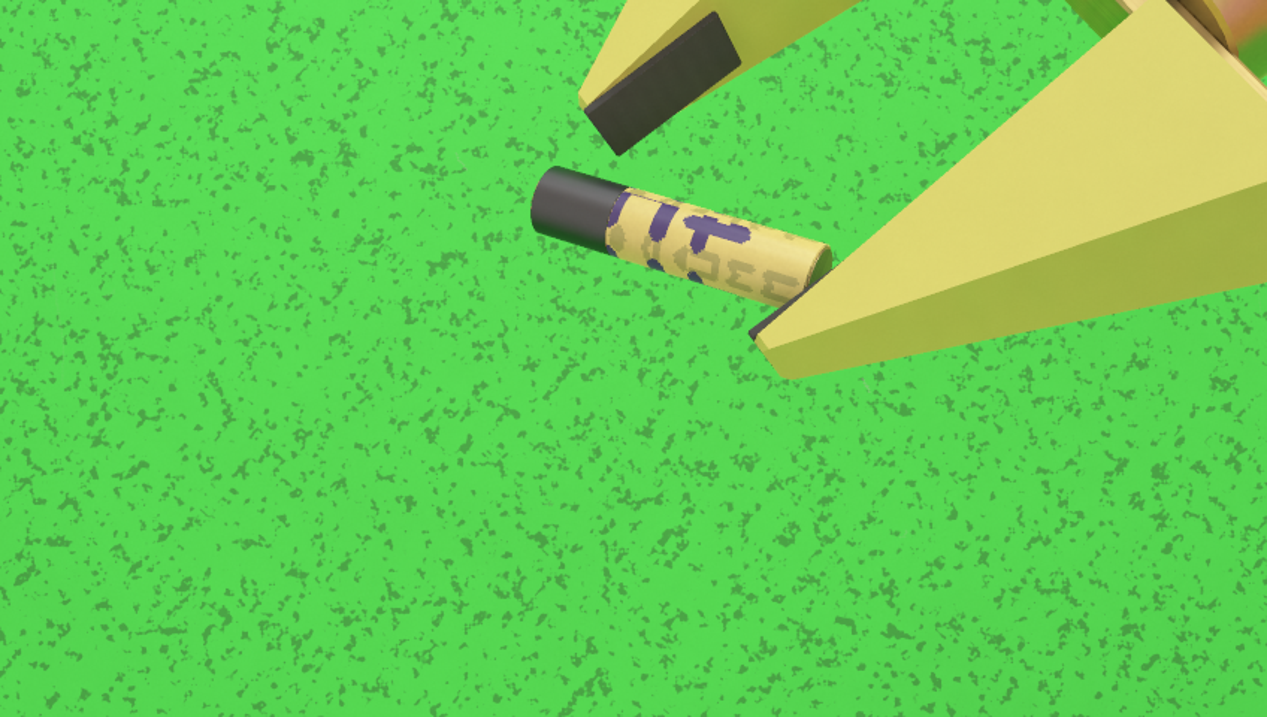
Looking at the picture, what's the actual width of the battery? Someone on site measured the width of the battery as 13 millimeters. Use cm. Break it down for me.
Physical size = 1.3 cm (given)
So the width is 1.3 cm.
